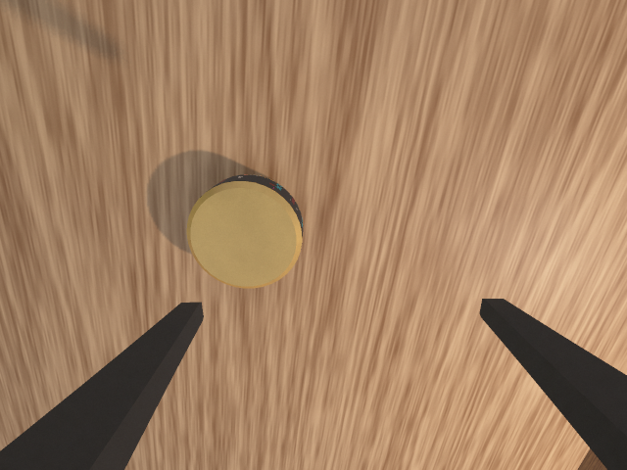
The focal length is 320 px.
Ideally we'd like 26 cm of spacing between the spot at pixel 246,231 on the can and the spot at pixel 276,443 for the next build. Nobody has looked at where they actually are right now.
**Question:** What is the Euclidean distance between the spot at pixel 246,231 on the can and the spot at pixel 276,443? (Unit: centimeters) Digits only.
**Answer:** 26.6

